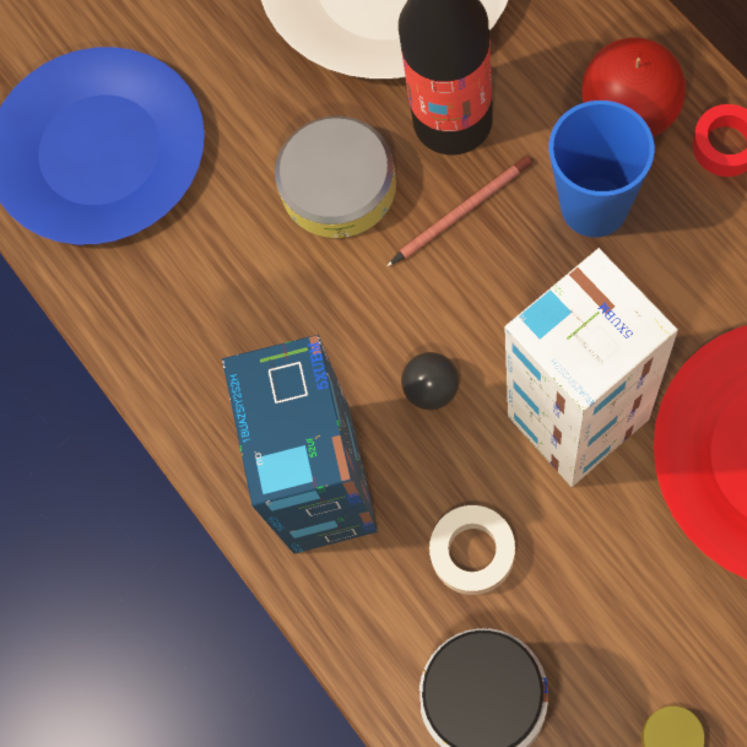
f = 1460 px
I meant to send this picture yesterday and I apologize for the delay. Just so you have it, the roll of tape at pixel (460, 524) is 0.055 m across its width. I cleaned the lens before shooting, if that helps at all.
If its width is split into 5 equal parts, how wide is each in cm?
1.1 centimeters

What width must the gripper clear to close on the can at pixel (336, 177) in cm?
~8.2 centimeters

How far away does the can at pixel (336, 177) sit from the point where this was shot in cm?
~102.3 centimeters

